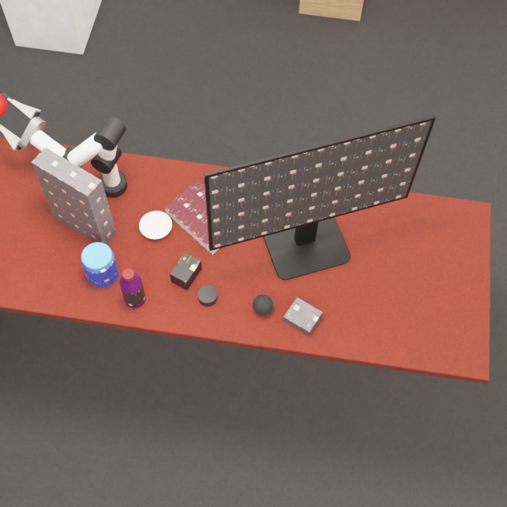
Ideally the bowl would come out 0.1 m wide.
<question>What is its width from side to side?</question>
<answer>0.09 m.</answer>
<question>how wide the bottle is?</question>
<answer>0.06 m.</answer>
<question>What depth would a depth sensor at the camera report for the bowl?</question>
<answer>2.23 m.</answer>
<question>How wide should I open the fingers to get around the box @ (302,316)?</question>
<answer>0.08 m.</answer>
